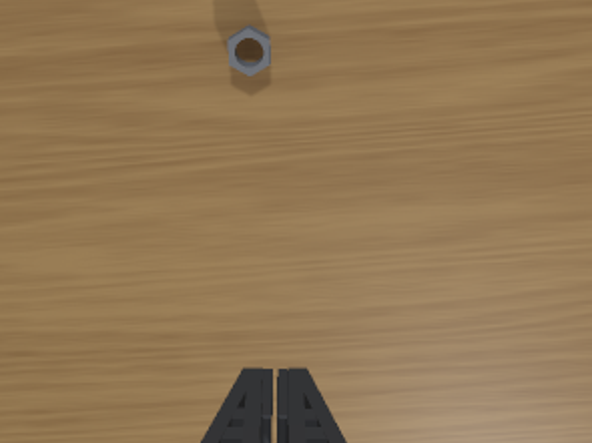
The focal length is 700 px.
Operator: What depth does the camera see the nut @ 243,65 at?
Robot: 21.8 centimetres
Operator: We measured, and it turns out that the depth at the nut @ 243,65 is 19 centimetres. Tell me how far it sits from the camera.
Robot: 19 centimetres
